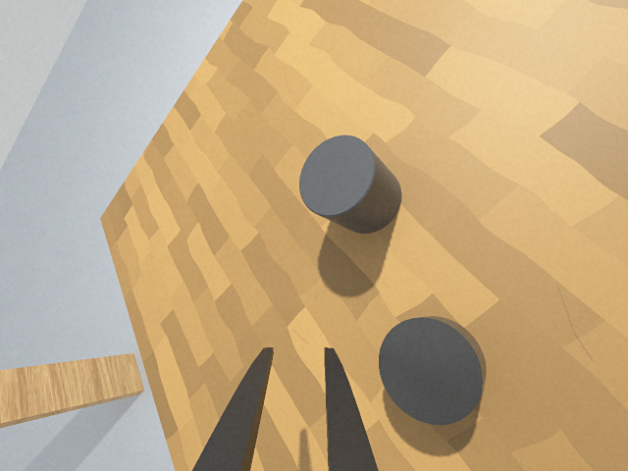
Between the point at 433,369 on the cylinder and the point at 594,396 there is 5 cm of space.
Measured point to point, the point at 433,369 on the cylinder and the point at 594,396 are 5 cm apart.
